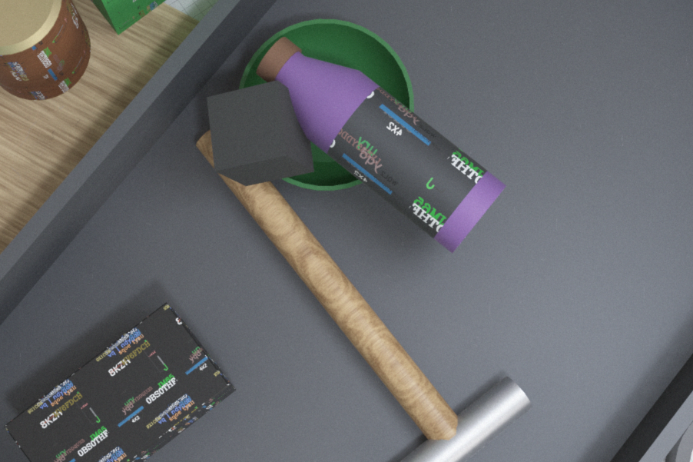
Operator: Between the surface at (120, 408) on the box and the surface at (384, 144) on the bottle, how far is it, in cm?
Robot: A straight line from the surface at (384, 144) on the bottle to the surface at (120, 408) on the box would be 23 centimetres long.
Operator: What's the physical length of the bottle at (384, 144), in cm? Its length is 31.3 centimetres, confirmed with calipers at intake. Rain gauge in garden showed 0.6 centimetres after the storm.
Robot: The overall length of the bottle at (384, 144) works out to 31.3 centimetres.
